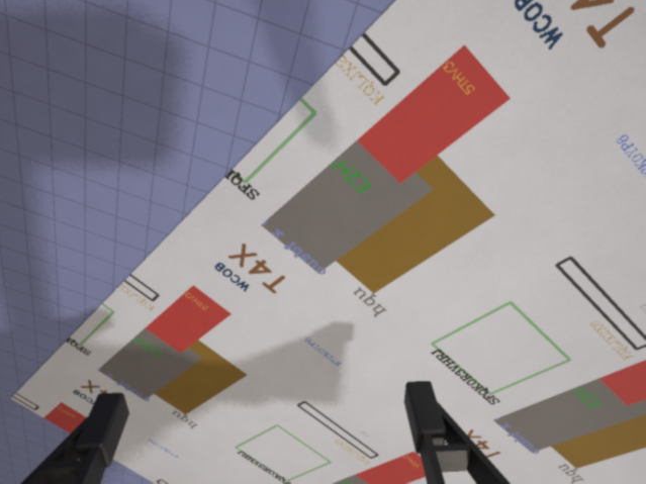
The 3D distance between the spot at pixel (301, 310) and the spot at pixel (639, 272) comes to 89mm.
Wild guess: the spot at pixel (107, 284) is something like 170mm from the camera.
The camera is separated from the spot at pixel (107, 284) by 159mm.
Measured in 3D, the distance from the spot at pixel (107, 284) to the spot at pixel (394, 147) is 101mm.
